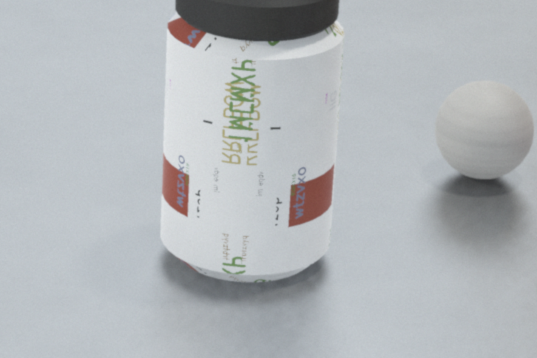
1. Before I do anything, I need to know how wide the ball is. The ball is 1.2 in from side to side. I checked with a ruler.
1.2 in
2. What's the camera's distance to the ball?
24 in
